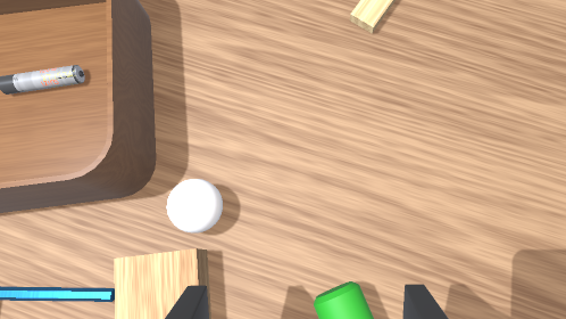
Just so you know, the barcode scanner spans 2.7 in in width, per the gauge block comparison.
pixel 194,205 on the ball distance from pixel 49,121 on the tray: 4.4 in
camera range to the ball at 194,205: 7.8 in
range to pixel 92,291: 8.4 in
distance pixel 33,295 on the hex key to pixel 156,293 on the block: 2.8 in
